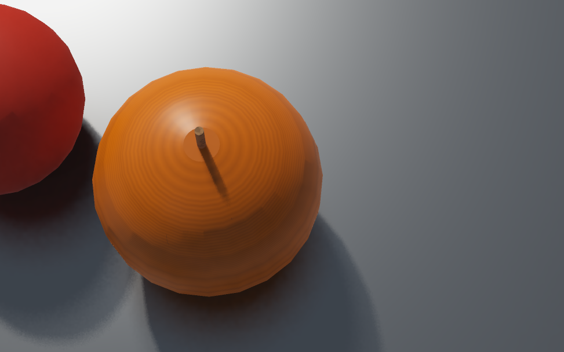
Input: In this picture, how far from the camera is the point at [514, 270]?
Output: It's roughly 312 millimeters from the lens.
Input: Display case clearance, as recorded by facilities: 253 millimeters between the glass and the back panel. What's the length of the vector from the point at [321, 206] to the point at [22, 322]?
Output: Just about 108 millimeters.
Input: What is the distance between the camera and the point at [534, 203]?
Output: The depth is 320 millimeters.
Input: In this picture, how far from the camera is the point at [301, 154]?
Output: About 267 millimeters from the camera.
